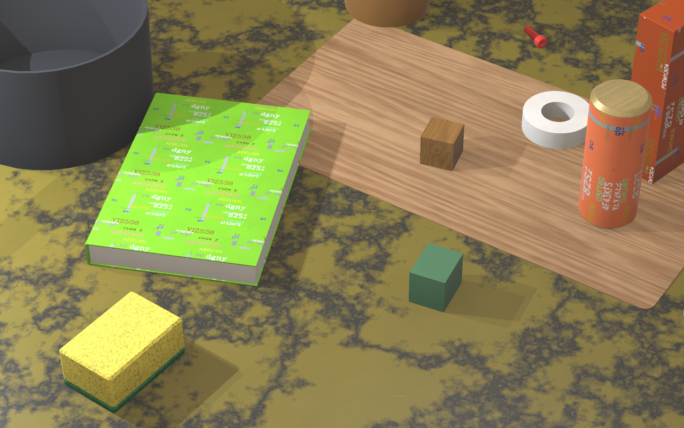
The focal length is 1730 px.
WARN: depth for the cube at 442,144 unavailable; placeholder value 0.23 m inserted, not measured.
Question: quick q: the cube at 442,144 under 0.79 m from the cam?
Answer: no

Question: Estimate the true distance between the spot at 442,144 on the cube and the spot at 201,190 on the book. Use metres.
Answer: 0.23

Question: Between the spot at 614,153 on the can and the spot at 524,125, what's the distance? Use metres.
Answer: 0.18

